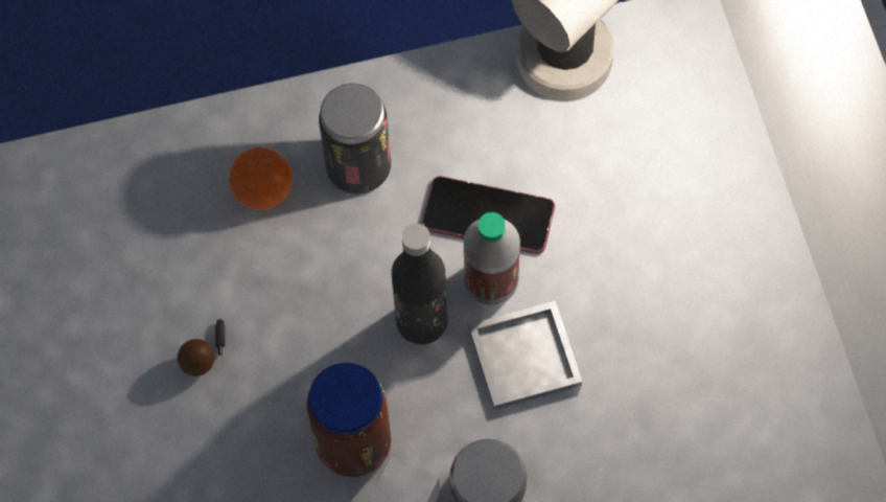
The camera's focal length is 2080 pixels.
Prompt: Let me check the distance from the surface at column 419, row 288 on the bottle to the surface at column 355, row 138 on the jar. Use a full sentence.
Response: Going straight from the surface at column 419, row 288 on the bottle to the surface at column 355, row 138 on the jar covers 0.2 metres.

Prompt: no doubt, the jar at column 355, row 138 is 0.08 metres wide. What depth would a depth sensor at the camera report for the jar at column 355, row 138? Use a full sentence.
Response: Relative to the camera, the jar at column 355, row 138 sits at a depth of 2.49 metres.

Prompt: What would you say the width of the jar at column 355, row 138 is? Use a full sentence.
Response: In reality, the jar at column 355, row 138 is 0.08 metres wide.

